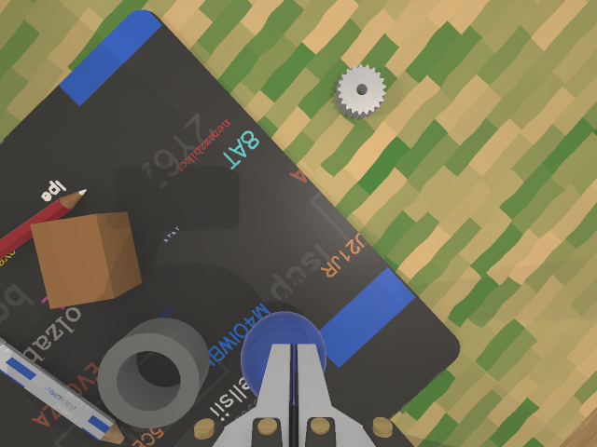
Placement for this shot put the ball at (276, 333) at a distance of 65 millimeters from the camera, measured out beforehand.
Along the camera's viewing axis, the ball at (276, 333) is 65 millimeters out.
